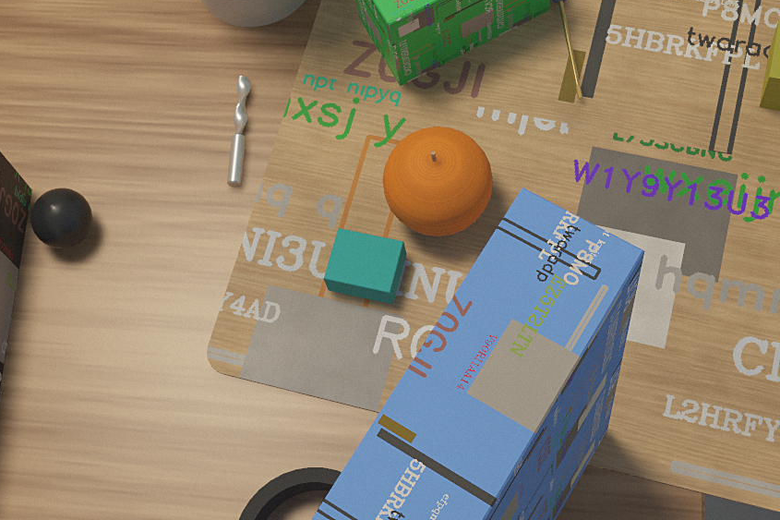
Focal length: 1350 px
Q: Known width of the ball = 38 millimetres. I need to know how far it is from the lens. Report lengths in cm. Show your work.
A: True span ≈ 3.8 cm, as given
Edges: (40, 239), (82, 197)
Apparent span = sqrt((82 - 40)^2 + (239 - 197)^2) = 59 px
Distance = focal length * true span / apparent span = 1350 * 3.8 / 59 = 86.9 cm
